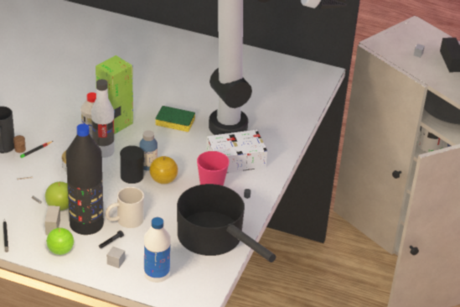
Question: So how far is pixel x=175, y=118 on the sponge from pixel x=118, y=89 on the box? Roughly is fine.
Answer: ~0.2 m

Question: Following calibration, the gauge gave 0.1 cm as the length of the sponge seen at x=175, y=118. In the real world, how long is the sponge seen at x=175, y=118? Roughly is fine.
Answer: That 0.1 cm doesn't fit this picture. I'd estimate 0.1 m.

